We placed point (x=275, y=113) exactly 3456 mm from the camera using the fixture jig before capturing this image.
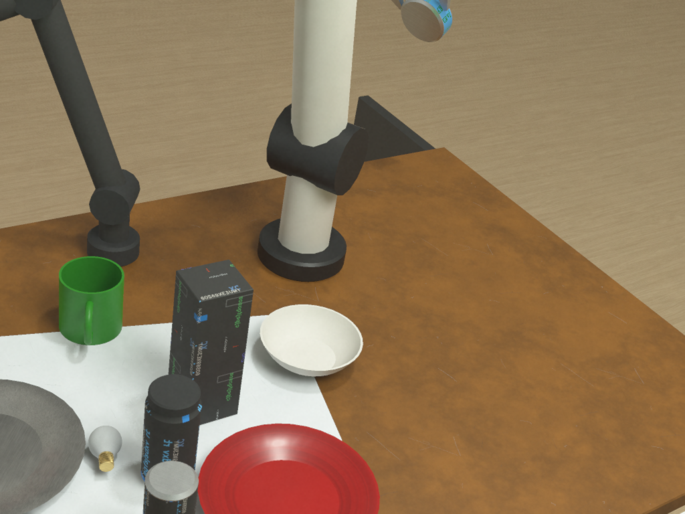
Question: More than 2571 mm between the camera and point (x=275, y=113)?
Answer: Yep.

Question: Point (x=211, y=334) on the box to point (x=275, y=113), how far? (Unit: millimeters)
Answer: The Euclidean distance from point (x=211, y=334) on the box to point (x=275, y=113) measures 2347 mm.

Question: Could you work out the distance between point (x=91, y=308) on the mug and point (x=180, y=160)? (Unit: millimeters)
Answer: Going straight from point (x=91, y=308) on the mug to point (x=180, y=160) covers 1837 mm.

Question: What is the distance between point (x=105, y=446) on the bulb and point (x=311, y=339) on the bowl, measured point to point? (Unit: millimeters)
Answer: As the crow flies, point (x=105, y=446) on the bulb to point (x=311, y=339) on the bowl is 362 mm.

